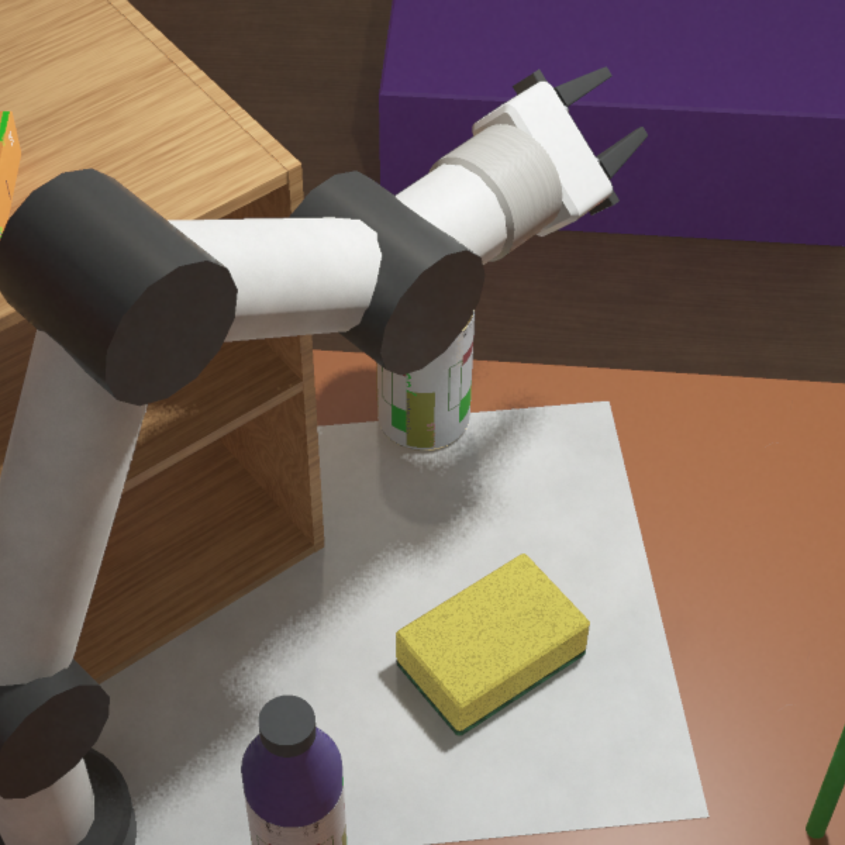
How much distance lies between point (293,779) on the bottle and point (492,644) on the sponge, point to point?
8.3 inches
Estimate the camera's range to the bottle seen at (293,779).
37.1 inches
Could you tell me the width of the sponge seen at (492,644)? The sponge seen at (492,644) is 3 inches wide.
3 inches
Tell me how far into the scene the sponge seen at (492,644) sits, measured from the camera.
43.9 inches
